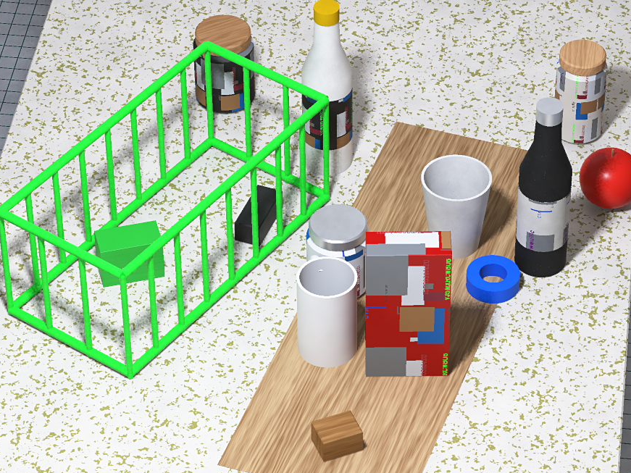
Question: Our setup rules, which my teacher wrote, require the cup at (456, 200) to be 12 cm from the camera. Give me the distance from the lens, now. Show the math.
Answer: Physical span ~ 12.0 cm
Edge pixels: (456, 155), (456, 258)
Span in the image = 258 - 155 = 103 px
Focal length ~ 2750 px
Depth = focal length * physical span / span in the image = 2750 * 12.0 / 103 = 320.4 cm
